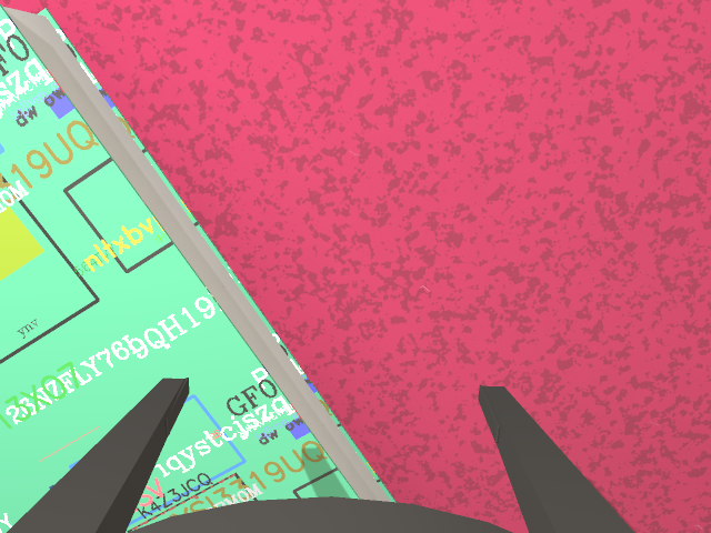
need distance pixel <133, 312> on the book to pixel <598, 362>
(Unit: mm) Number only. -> 166
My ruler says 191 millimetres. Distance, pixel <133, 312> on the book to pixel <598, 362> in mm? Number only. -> 191
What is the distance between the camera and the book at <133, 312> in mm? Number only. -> 211
